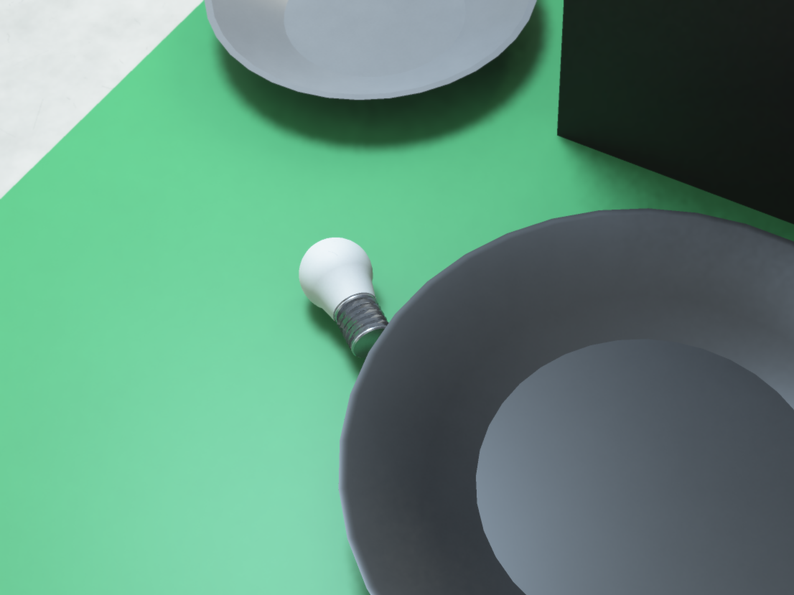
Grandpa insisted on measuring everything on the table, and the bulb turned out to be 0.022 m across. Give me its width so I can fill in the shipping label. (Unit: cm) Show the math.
Real span = 2.2 cm (as stated)
Answer: 2.2 cm
